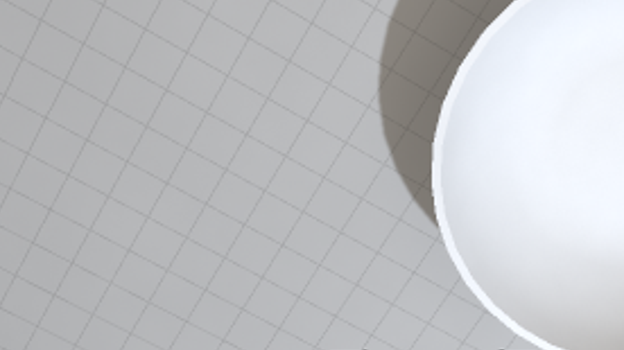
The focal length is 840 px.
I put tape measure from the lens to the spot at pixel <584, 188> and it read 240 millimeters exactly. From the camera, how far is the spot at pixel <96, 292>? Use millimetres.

That's 279 millimeters.

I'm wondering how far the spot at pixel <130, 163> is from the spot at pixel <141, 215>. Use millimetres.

17 millimeters

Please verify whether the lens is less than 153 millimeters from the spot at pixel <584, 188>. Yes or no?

No

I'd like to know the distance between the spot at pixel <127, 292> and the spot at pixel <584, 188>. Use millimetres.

143 millimeters

